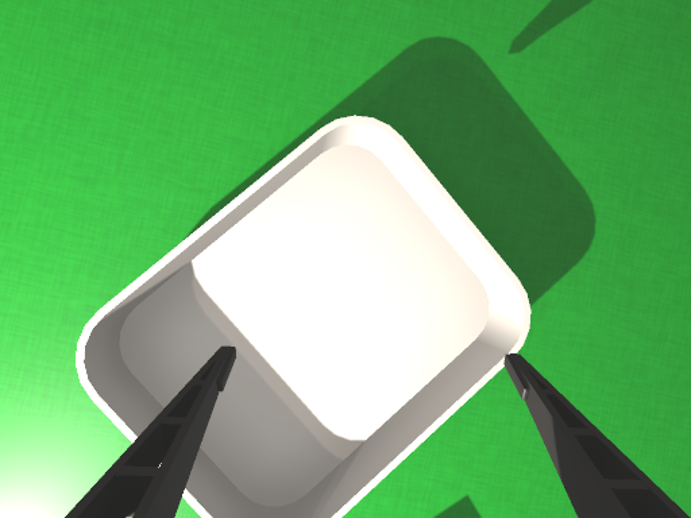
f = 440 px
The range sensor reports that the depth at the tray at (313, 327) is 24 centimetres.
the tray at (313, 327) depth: 24 centimetres
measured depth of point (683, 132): 26.9 centimetres
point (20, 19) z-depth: 22.6 centimetres
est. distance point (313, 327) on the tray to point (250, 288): 4.1 centimetres
